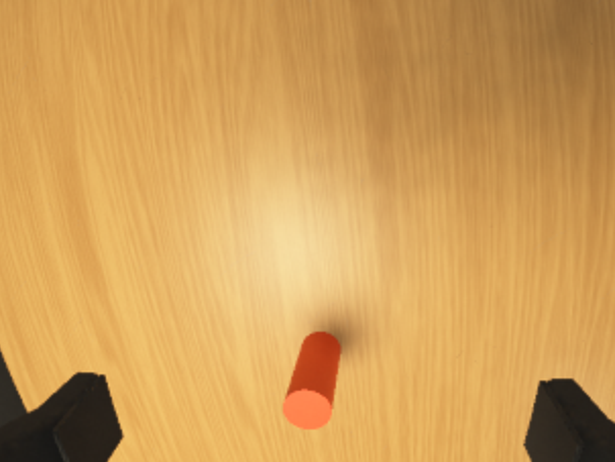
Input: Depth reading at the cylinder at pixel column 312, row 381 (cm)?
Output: 22.4
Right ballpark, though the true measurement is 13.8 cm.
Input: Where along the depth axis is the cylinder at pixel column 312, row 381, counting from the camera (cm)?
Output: 13.8
